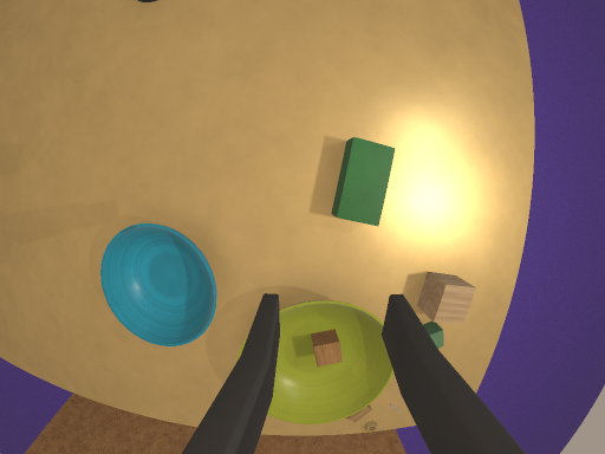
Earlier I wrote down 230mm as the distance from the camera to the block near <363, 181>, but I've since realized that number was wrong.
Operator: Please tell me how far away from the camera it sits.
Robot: about 291mm
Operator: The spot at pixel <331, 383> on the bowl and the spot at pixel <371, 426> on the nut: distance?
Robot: about 138mm
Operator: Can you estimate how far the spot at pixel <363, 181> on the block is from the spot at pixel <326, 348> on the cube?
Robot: about 199mm
